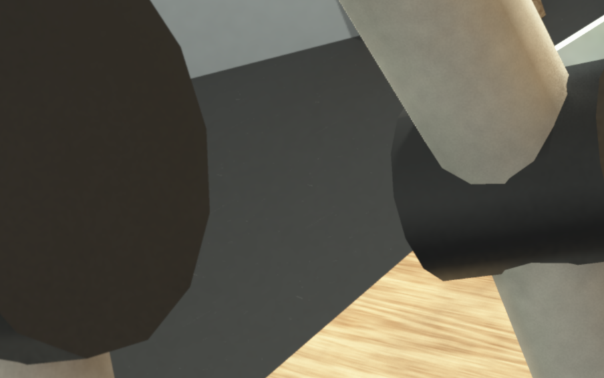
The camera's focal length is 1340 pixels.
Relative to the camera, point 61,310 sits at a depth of 25.6 cm.
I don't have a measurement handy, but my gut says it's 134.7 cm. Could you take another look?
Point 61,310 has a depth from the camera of 25.6 cm.
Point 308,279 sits 266.2 cm from the camera.
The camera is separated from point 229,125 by 365.4 cm.
